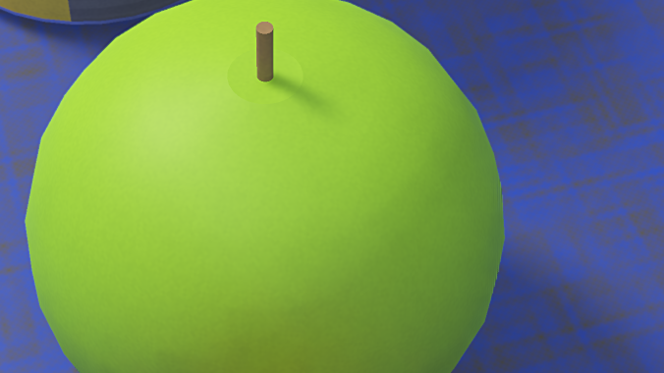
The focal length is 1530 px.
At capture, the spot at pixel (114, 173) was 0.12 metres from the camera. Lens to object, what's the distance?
According to the information above, 0.12 metres.
